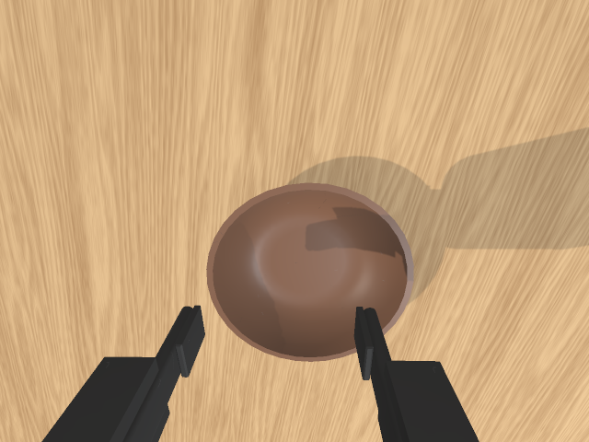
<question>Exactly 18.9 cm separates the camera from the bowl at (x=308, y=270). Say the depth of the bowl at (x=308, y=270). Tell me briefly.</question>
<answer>It's 18.9 cm away.</answer>
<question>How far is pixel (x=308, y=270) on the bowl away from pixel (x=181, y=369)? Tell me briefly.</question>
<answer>It comes to 9.2 cm.</answer>
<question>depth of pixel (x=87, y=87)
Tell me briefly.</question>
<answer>That's 15.9 cm.</answer>
